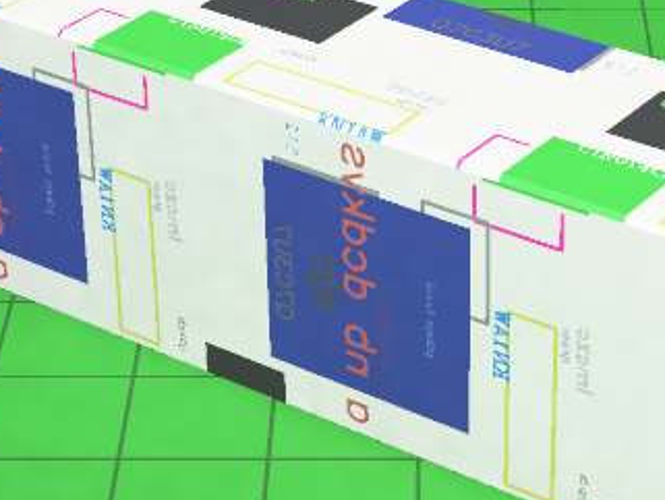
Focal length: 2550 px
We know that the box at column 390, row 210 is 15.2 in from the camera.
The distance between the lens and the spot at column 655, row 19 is 21.4 in.
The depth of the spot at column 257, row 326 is 16.4 in.
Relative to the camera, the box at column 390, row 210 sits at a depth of 15.2 in.
